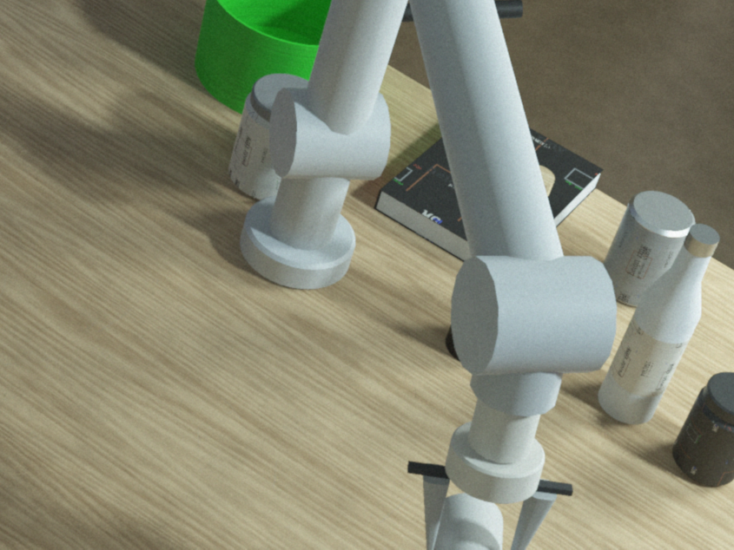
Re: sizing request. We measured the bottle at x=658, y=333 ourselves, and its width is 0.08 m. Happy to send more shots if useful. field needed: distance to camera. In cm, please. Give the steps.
Actual span = 8.0 cm (from the question)
Endpoints: (635, 310), (691, 335)
Apparent span = √((691 - 635)² + (335 - 310)²) = 61 px
Focal length ≈ 1910 px
Depth = focal length · actual span / apparent span = 1910 · 8.0 / 61 = 250.5 cm
